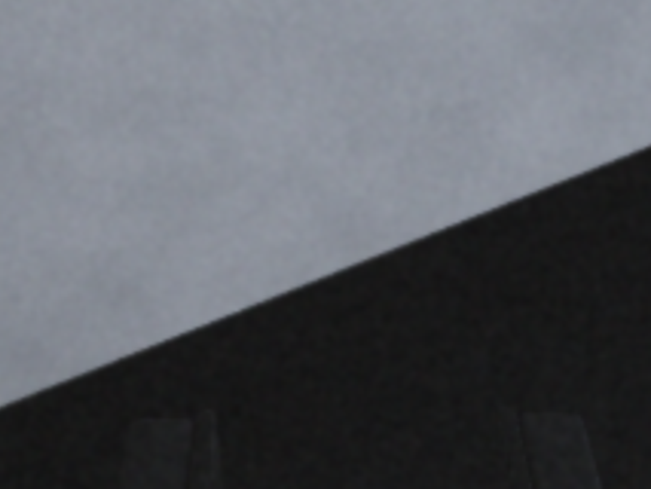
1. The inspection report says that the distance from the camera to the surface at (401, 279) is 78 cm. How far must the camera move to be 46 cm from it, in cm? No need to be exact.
32
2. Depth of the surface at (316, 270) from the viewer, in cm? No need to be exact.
44
